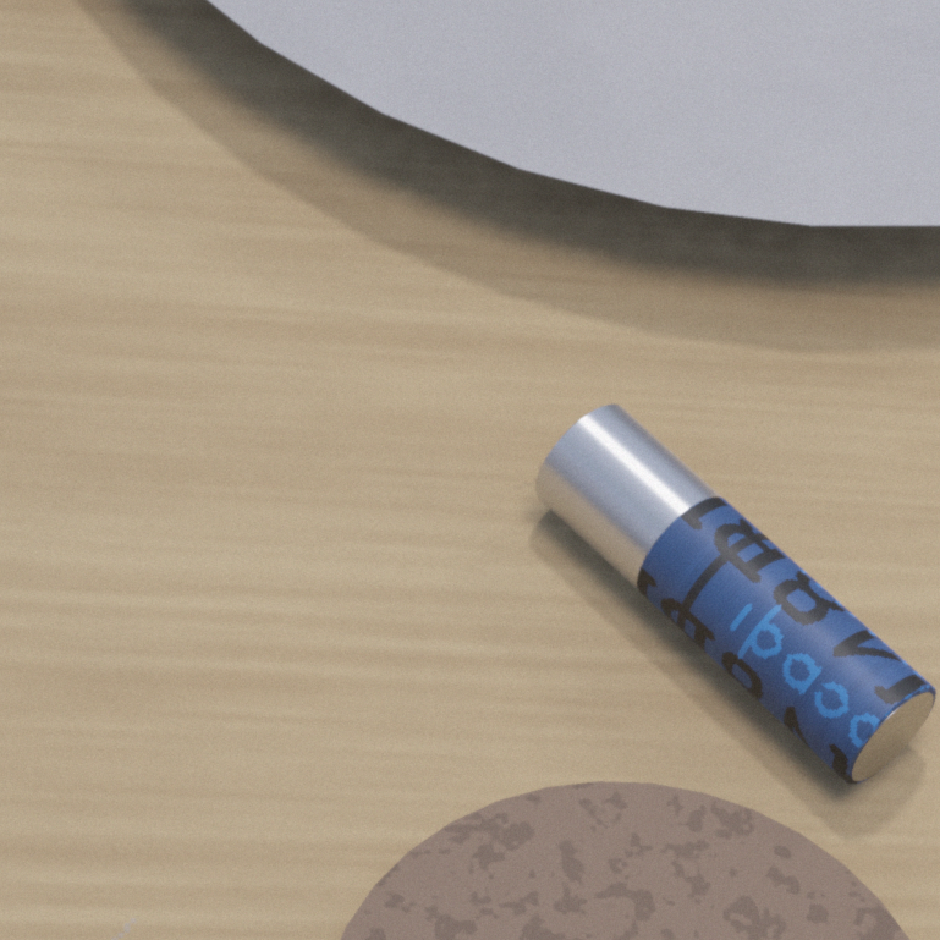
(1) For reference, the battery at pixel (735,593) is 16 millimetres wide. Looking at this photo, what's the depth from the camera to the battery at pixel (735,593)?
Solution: The camera is 447 millimetres from the battery at pixel (735,593).
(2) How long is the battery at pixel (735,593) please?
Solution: It's 60 millimetres long.
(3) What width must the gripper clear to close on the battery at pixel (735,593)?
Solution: According to the information above, 16 millimetres.
